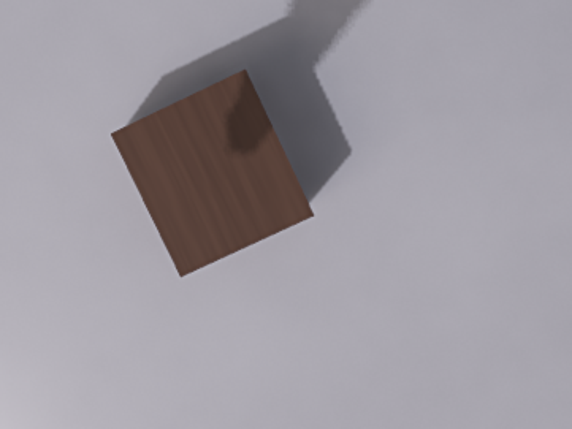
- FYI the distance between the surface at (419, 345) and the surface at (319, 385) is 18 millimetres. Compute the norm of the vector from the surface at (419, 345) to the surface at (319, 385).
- 18 millimetres
